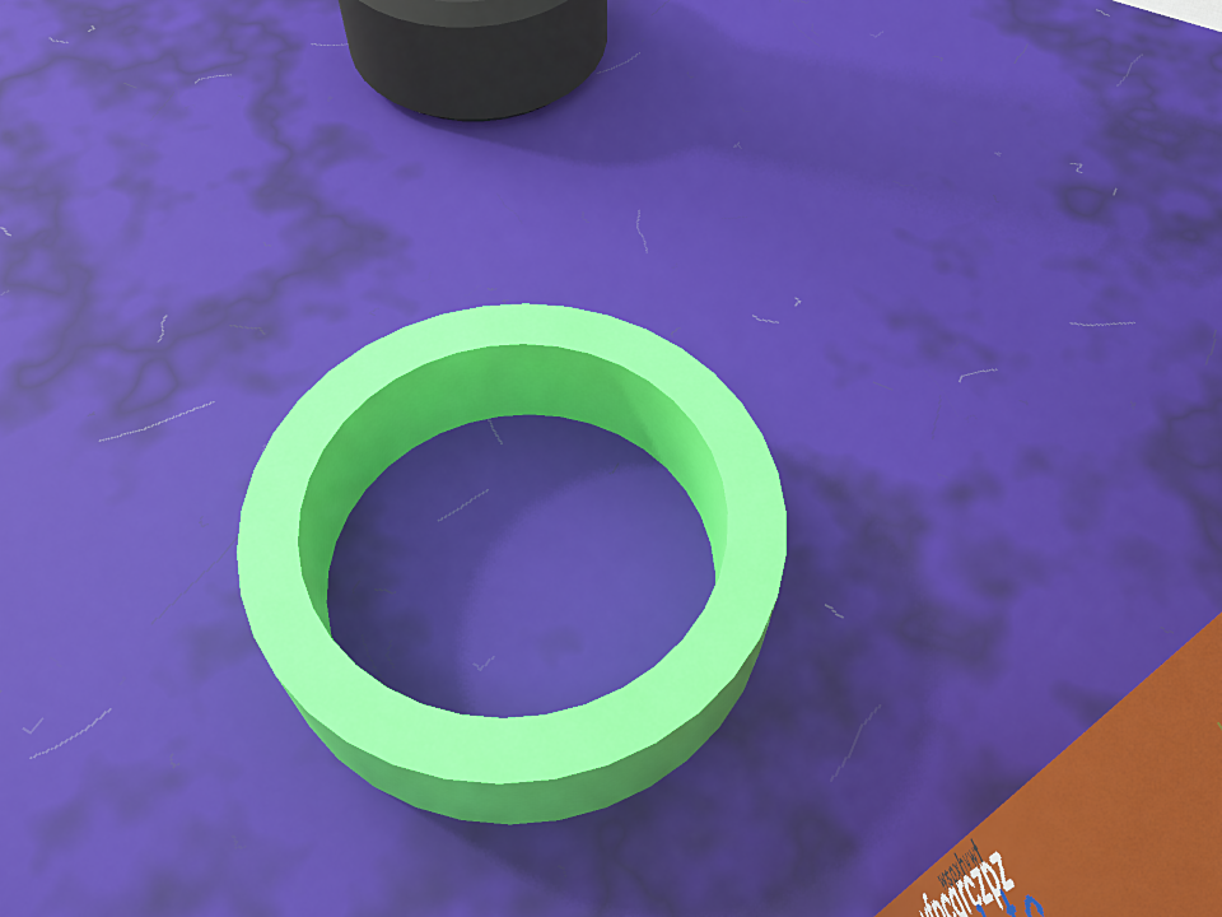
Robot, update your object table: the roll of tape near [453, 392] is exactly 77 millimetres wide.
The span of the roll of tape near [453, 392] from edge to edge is 77 millimetres.
